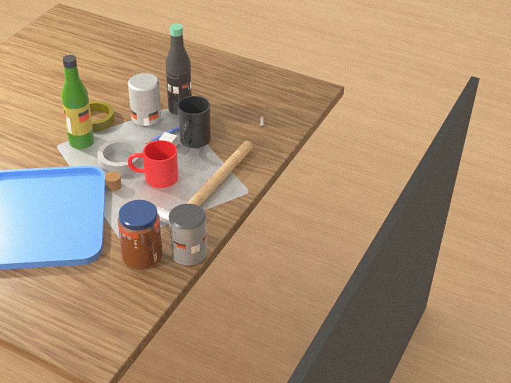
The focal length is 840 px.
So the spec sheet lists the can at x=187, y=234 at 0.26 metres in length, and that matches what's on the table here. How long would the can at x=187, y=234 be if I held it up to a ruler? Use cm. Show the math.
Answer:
Actual size ≈ 26.0 cm (your figure)
There's nothing to calculate: the length is 26.0 cm.
